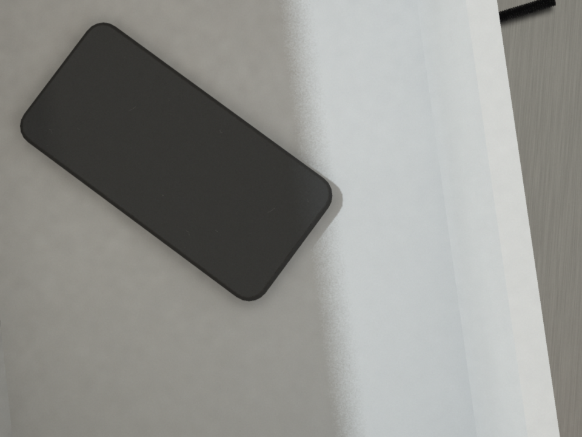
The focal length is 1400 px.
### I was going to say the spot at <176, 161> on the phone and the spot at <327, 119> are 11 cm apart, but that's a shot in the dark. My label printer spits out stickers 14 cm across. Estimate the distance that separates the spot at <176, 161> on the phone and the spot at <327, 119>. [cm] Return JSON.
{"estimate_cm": 8.2}

